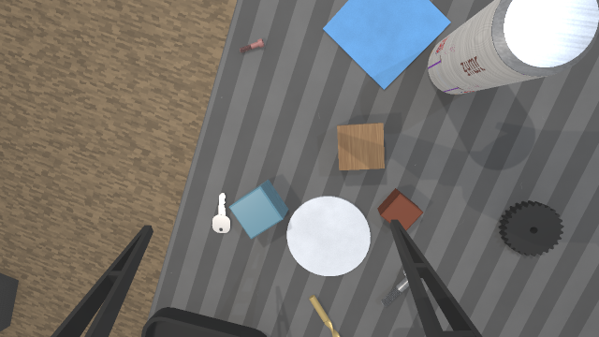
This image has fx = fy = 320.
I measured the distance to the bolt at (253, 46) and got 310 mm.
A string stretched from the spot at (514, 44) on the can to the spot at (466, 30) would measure 49 mm.
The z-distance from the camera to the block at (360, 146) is 280 mm.
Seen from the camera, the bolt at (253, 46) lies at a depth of 310 mm.
